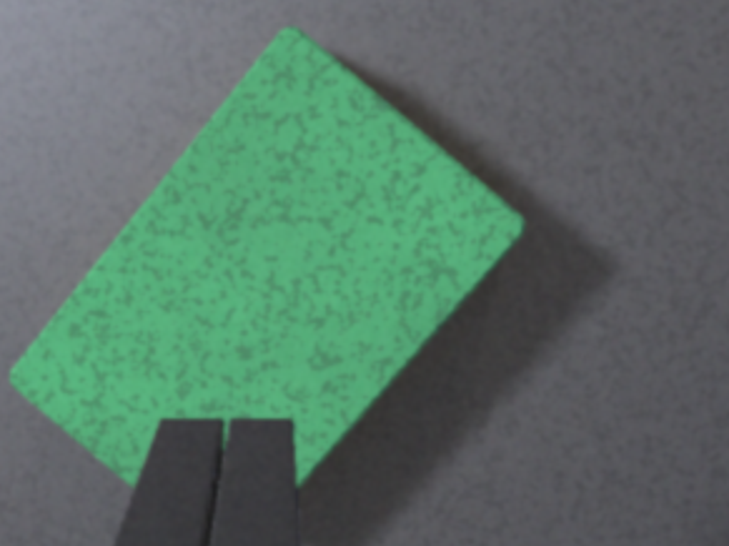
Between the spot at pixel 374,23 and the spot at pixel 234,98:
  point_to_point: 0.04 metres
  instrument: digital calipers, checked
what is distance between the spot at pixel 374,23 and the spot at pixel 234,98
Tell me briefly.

0.04 metres

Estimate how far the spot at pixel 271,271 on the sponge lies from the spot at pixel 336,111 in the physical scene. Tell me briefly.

0.03 metres

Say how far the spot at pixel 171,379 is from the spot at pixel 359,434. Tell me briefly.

0.047 metres

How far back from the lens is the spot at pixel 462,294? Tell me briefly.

0.181 metres from the camera.

